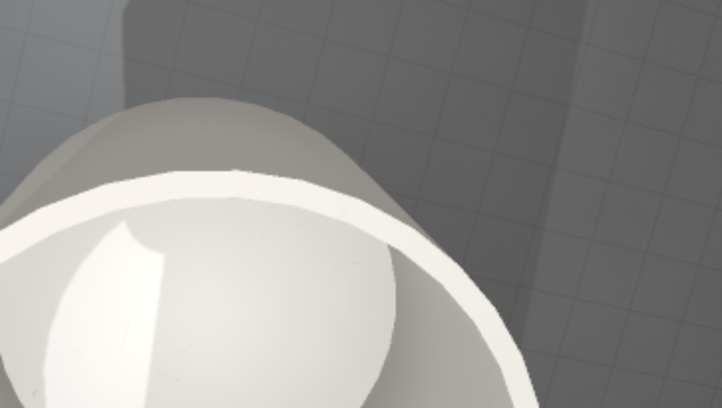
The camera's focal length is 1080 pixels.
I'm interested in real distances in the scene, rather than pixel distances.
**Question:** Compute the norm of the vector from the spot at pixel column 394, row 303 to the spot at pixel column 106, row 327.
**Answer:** 2.2 inches

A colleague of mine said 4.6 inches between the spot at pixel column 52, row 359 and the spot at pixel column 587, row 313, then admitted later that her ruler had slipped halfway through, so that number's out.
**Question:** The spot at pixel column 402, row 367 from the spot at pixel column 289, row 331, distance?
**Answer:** 1 inch

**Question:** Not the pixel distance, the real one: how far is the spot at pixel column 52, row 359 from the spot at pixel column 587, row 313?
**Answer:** 4.3 inches

